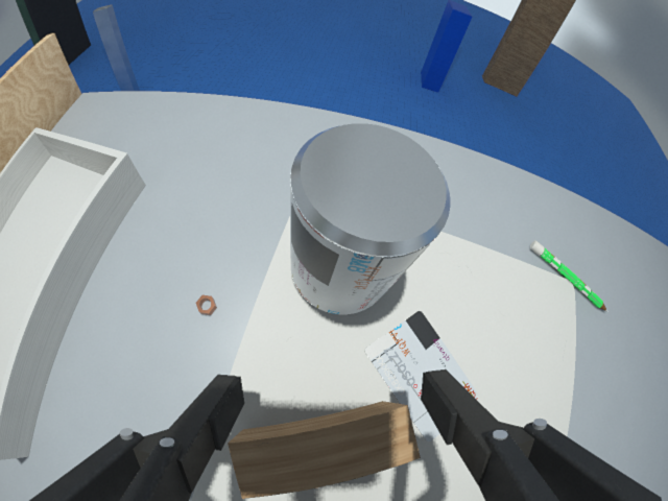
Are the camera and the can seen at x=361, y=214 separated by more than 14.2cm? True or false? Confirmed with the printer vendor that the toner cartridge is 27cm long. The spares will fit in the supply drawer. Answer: False.
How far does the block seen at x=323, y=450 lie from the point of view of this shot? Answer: 12.9cm.
